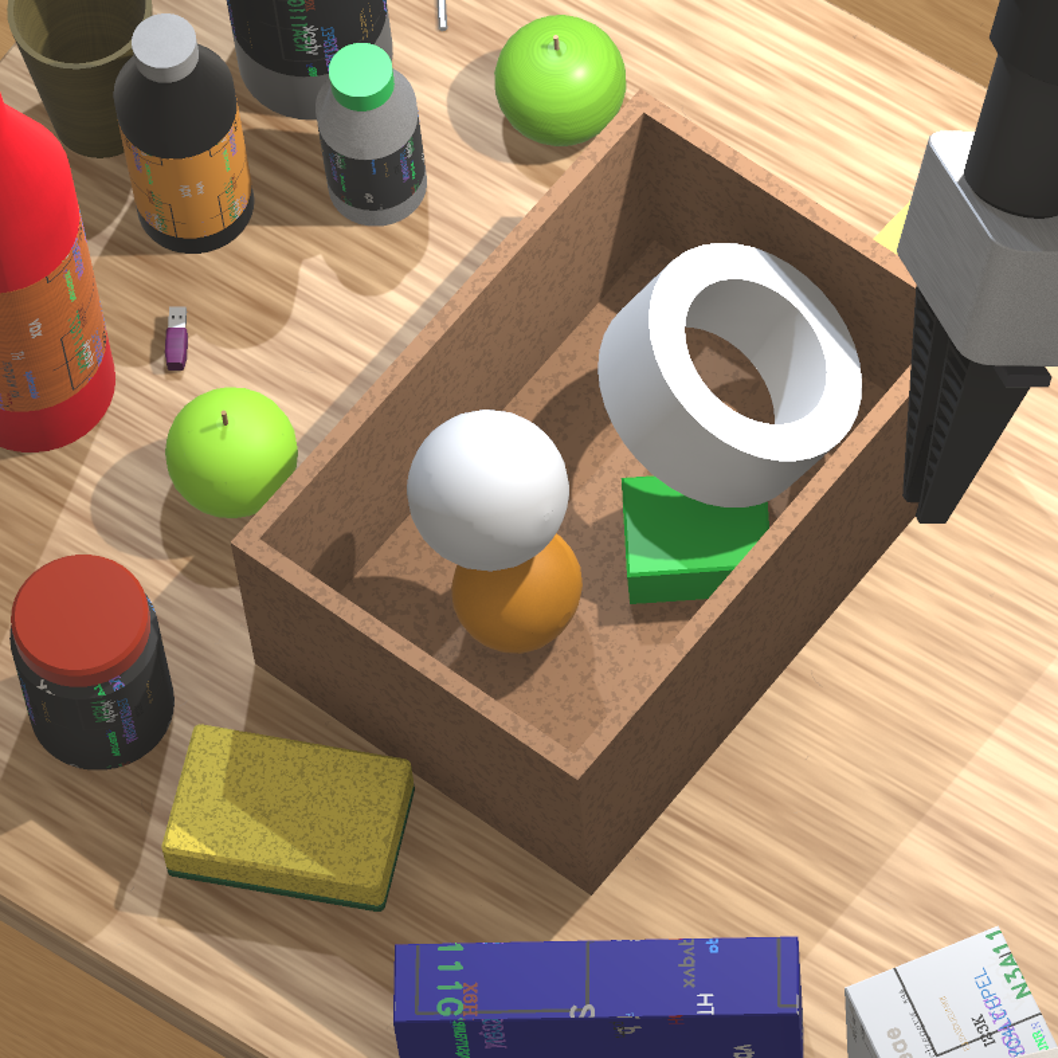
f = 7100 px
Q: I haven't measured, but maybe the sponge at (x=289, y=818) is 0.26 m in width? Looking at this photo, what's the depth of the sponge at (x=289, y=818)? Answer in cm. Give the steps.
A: True size ≈ 7.1 cm
Endpoints: (275, 893), (301, 742)
Size in the image = √((301 - 275)² + (893 - 742)²) = 153 px
Distance from the camera = focal length · true size / size in the image = 7100 · 7.1 / 153 = 329.5 cm
